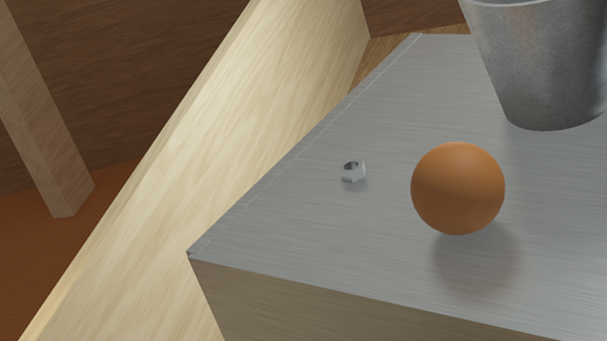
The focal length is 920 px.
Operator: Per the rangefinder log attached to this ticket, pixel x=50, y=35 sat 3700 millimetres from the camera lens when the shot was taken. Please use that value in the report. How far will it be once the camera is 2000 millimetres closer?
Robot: 1700 millimetres.
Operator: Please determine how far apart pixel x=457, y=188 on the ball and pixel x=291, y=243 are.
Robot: Approximately 113 millimetres.
